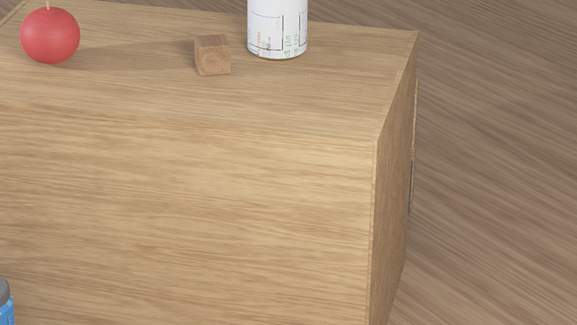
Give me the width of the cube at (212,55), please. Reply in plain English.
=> 0.04 meters or so.
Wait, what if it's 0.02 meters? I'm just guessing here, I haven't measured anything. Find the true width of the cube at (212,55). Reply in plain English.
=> It's about 0.04 meters across.
